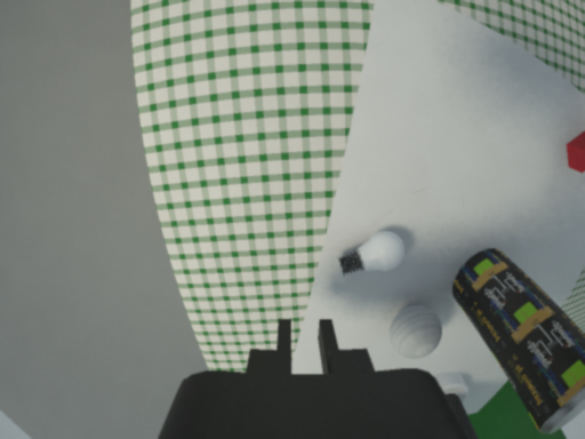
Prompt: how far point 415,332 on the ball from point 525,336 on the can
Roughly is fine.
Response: roughly 7 centimeters

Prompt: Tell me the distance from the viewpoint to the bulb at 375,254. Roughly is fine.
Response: roughly 16 centimeters

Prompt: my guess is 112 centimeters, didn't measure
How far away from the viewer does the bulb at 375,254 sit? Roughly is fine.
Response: roughly 16 centimeters

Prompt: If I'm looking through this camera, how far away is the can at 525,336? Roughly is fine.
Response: roughly 12 centimeters

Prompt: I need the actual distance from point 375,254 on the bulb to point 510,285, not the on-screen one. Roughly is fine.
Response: roughly 9 centimeters

